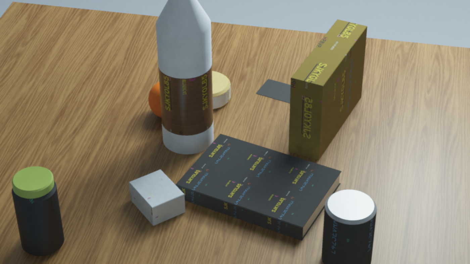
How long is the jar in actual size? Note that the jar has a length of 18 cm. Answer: 18 cm
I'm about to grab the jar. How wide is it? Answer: approx. 8 cm
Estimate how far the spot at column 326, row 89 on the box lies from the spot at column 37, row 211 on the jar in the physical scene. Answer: approx. 65 cm
